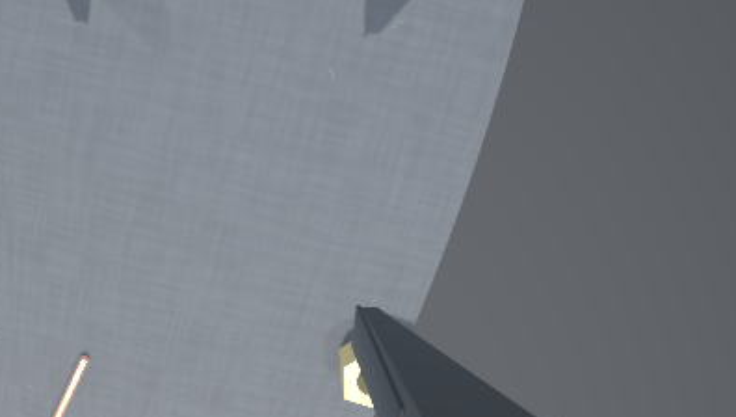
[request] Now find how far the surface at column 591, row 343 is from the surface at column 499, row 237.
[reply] 77 millimeters.
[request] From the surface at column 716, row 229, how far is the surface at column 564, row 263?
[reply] 84 millimeters.
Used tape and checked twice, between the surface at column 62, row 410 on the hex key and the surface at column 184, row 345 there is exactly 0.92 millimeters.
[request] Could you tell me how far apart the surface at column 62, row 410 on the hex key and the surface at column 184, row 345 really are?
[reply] It looks closer to 63 millimeters, so I'd double-check that 0.92 millimeters.
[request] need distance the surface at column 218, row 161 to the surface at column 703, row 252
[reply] 220 millimeters.
